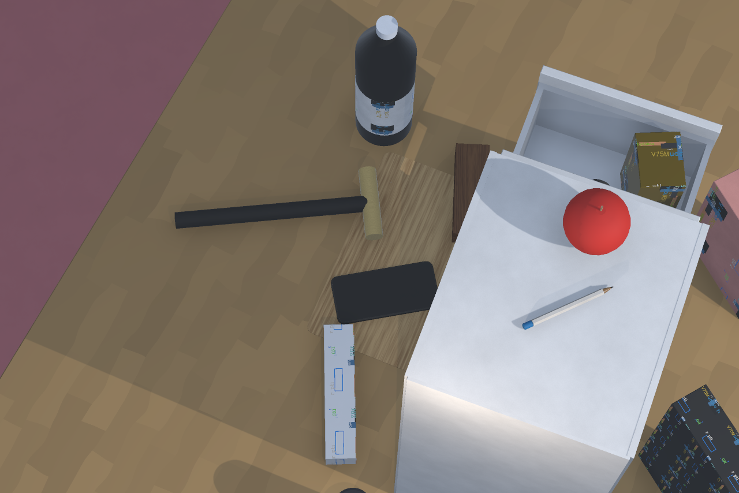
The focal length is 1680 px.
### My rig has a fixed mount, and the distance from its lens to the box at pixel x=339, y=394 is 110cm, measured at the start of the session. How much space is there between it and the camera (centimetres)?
110cm

